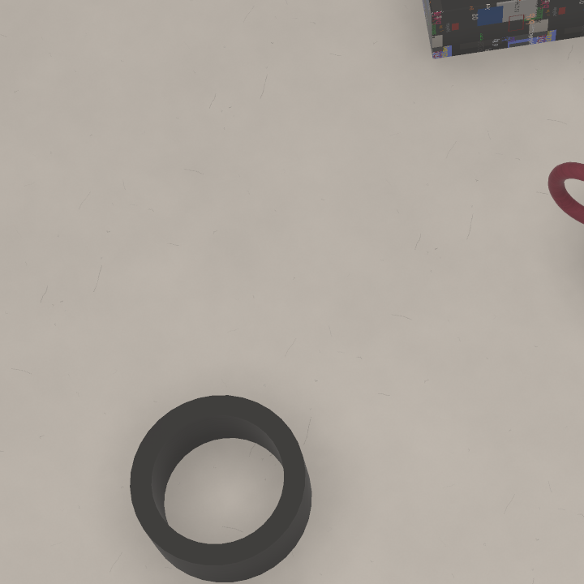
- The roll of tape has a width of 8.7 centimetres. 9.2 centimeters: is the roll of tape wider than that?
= no
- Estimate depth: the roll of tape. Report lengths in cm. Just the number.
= 94
